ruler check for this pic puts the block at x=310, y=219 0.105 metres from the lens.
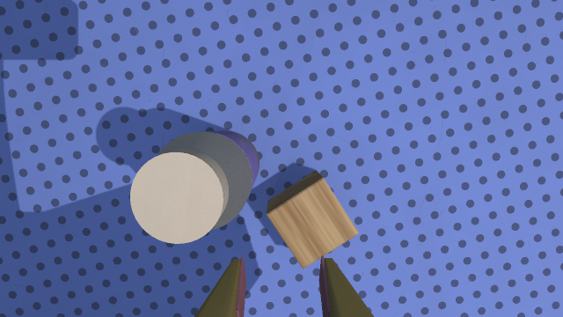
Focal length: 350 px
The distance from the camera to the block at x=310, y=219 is 0.105 metres.
